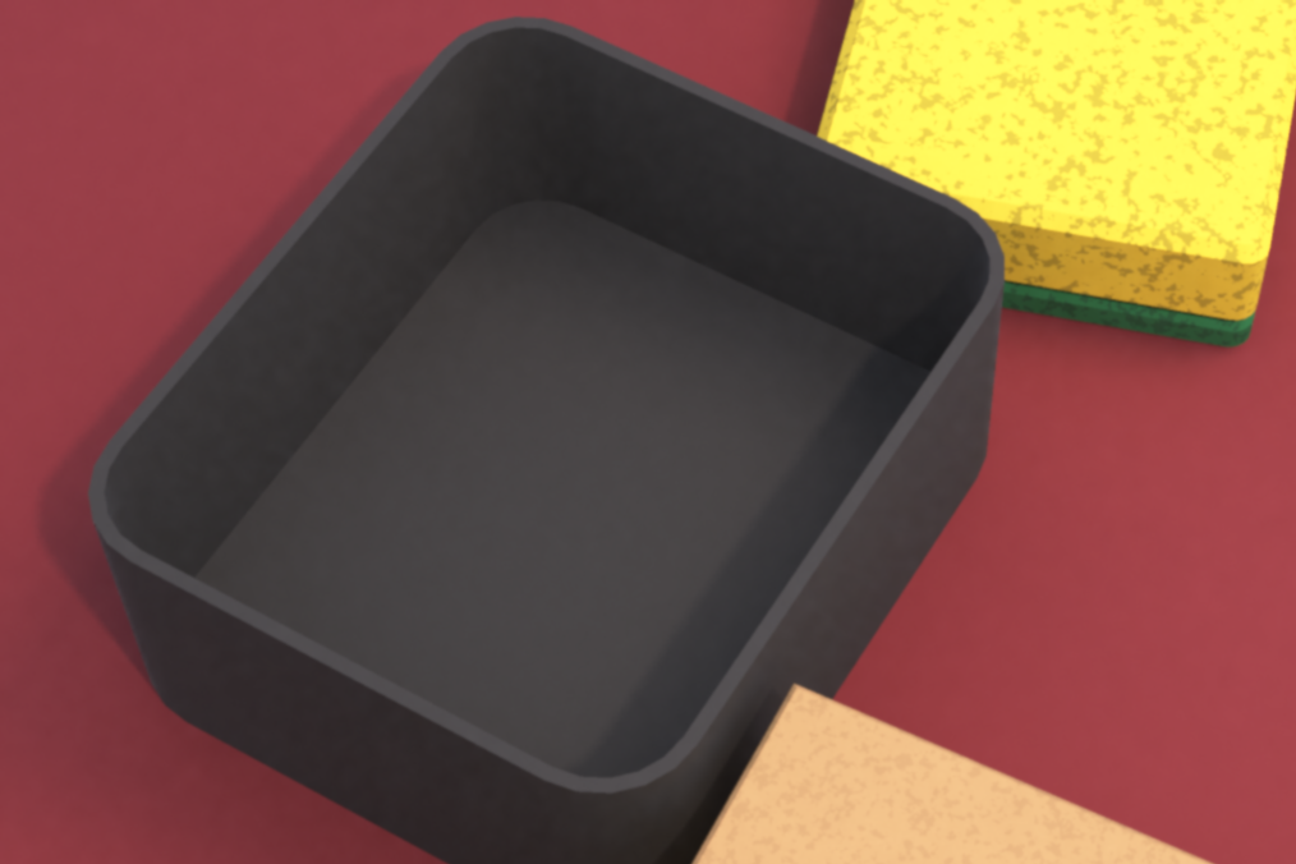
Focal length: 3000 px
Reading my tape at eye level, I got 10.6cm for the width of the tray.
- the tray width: 10.6cm
